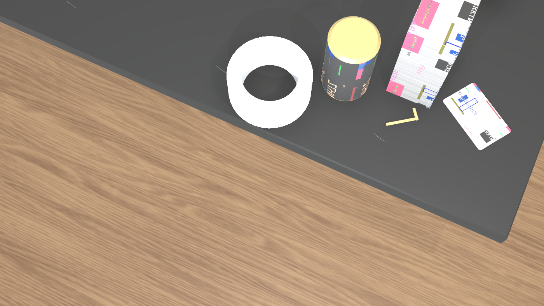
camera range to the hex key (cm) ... 99
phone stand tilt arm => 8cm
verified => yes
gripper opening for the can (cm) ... 6
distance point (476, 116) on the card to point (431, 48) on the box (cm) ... 18
